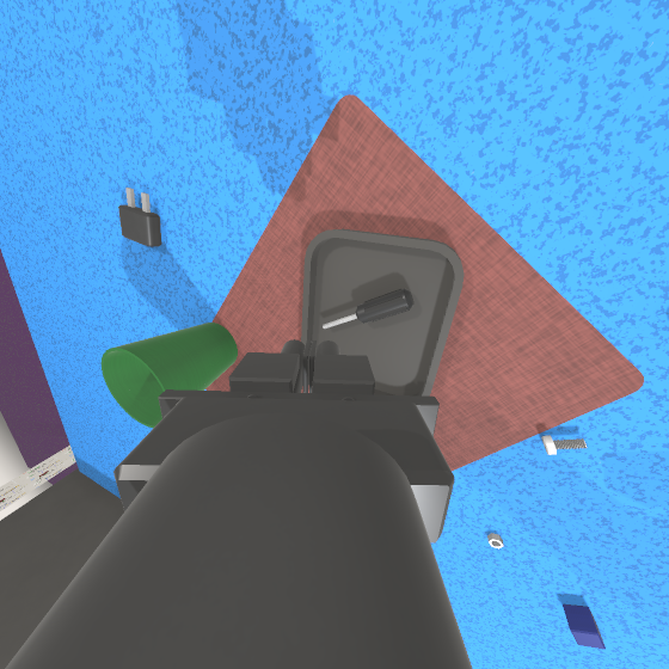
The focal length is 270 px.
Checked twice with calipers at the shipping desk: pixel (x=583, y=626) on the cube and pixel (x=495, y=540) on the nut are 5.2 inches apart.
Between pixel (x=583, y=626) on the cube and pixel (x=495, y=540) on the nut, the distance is 5.2 inches.
